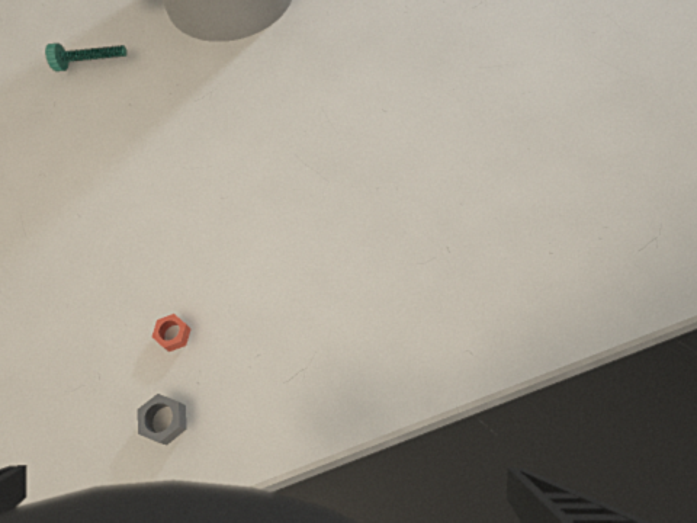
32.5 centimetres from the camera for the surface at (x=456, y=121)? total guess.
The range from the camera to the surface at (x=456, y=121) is 26.1 centimetres.
